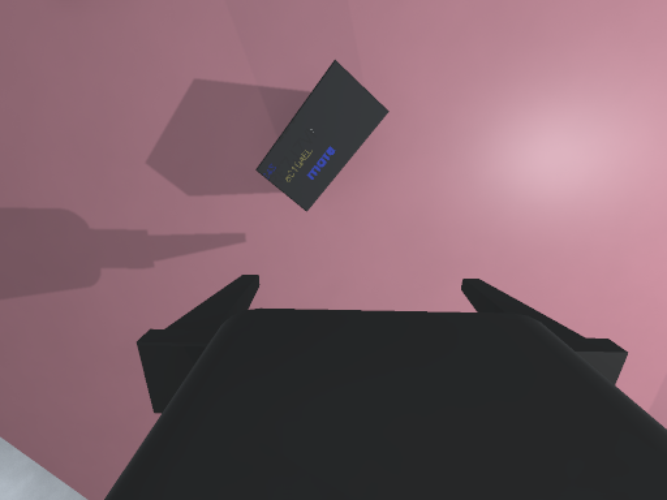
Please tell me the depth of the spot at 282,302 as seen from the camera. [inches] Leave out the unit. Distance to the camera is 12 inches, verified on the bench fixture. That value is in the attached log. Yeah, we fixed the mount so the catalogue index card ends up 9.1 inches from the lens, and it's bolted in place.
12
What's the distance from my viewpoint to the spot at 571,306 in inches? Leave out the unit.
11.6
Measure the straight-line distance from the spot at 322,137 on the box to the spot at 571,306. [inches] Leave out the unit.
12.1
